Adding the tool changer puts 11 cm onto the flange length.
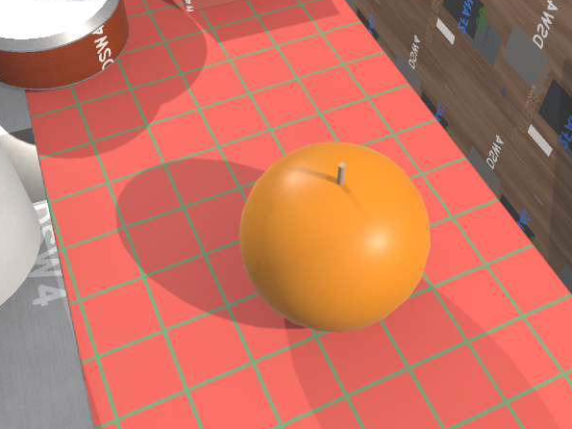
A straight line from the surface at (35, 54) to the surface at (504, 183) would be 50.1 cm long.
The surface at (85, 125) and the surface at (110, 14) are 5.9 cm apart.
